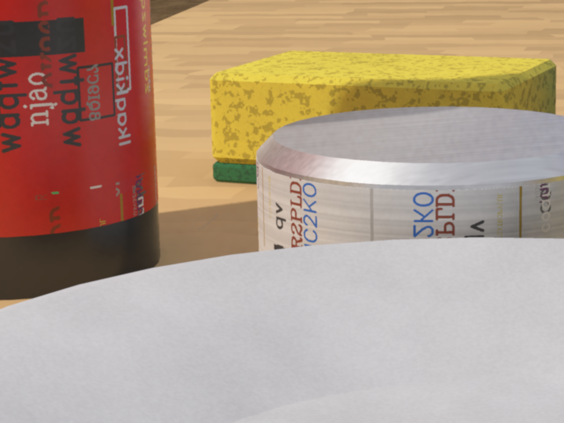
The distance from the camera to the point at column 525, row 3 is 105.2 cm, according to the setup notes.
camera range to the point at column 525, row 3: 105.2 cm
